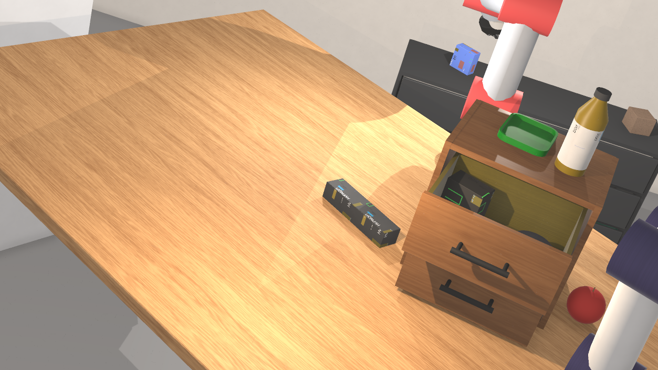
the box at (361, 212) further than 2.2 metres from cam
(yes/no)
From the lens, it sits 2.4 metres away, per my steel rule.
Yes

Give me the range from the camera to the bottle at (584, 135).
2.1 metres

